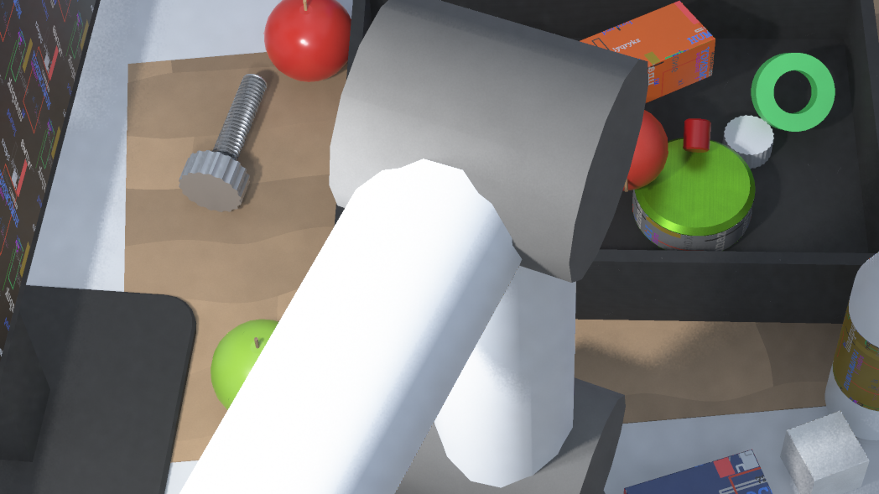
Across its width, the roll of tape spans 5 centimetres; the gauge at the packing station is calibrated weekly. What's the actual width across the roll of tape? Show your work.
Physical size = 5.0 cm, as given
No estimate is needed, so the answer is 5.0 cm.
